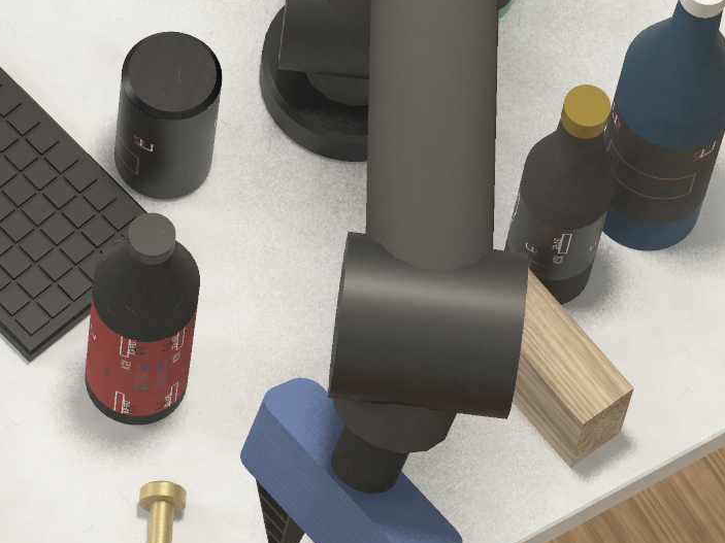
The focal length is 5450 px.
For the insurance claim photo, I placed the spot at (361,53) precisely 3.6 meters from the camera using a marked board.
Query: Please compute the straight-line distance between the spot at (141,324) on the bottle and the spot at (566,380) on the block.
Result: Approx. 0.29 meters.
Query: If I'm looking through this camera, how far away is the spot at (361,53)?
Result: 3.6 meters.
